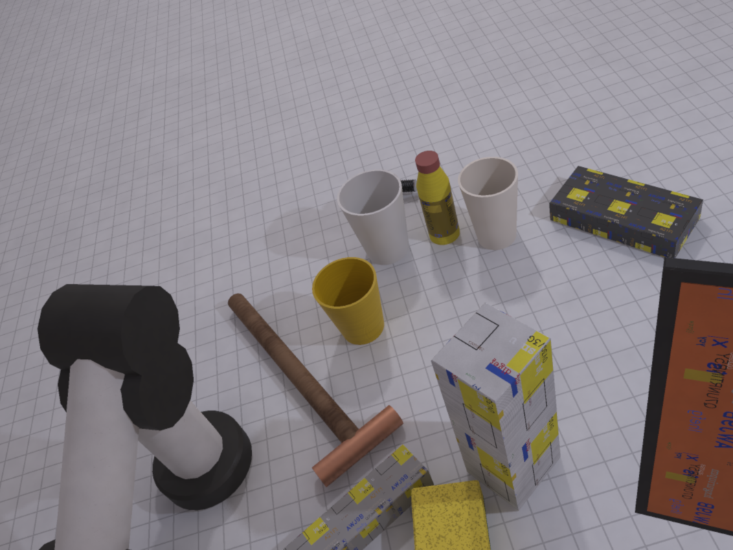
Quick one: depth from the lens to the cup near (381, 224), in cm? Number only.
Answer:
86.1
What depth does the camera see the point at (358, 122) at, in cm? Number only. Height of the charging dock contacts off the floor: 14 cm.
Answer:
117.3
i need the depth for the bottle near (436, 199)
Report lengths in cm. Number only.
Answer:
86.6
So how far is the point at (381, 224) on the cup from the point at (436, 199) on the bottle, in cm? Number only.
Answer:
7.9
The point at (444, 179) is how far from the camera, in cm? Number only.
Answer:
85.7
